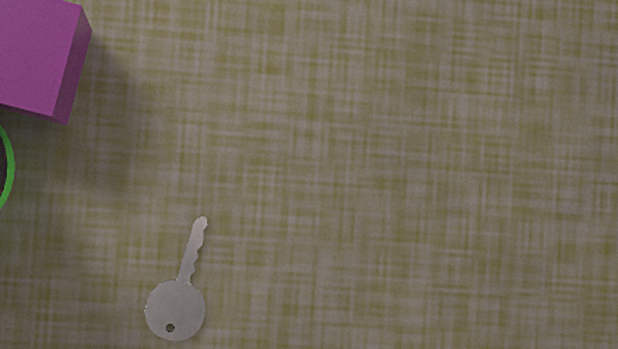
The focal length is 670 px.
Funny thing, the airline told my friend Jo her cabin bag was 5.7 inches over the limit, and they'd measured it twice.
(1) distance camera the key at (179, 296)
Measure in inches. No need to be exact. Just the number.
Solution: 12
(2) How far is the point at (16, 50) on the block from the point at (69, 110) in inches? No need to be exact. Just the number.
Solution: 2
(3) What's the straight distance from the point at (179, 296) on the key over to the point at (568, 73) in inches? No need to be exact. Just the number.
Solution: 8
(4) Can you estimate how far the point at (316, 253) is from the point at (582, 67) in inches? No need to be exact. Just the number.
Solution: 6
